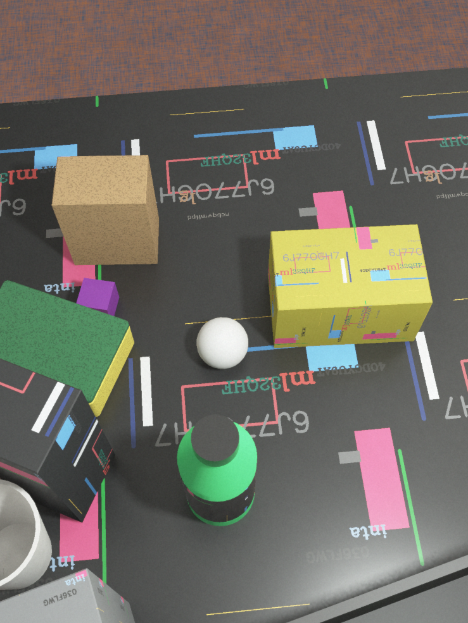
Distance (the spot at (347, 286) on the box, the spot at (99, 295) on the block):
21 cm.
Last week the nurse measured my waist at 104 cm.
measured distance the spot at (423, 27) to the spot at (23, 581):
155 cm.
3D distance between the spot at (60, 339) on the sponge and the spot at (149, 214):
13 cm.
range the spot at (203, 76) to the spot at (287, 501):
124 cm.
